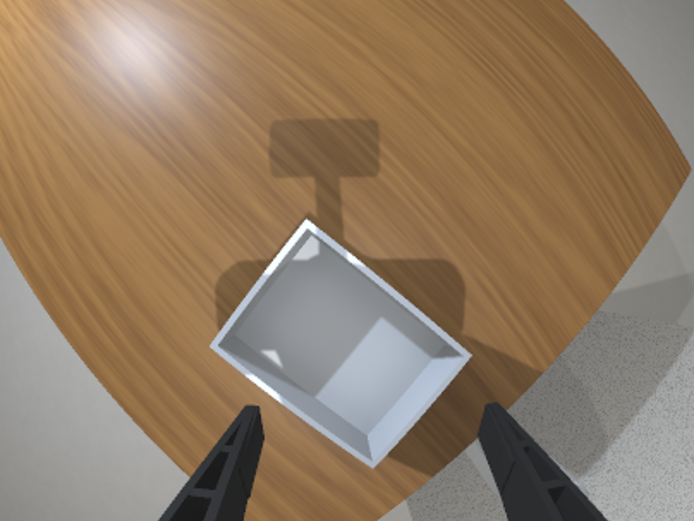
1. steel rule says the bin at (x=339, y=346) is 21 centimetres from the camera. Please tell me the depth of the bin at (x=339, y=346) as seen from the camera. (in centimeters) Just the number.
21
